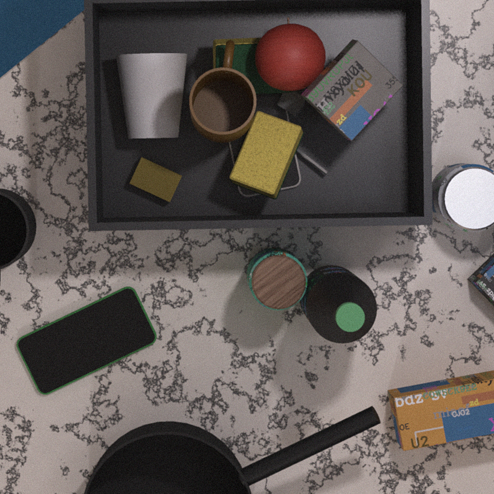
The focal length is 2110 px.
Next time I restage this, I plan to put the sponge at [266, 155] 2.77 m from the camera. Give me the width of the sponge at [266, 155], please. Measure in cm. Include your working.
Distance ~ 239.2 cm
Edge pixels: (242, 145), (290, 165)
Span in pixels = sqrt((290 - 242)**2 + (165 - 145)**2) = 52 px
True span = distance * span in pixels / focal length = 239.2 * 52 / 2110 = 5.9 cm
